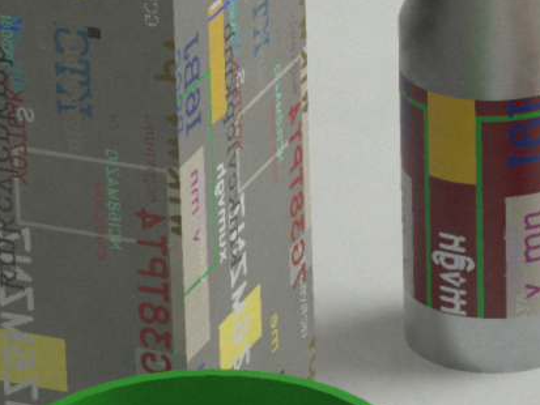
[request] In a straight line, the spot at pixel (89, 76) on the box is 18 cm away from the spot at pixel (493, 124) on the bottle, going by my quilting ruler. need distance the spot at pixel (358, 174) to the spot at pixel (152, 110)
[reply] Around 31 cm.
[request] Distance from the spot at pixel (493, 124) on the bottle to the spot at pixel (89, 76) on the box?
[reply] 18 cm.
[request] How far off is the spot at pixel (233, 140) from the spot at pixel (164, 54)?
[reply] Around 5 cm.
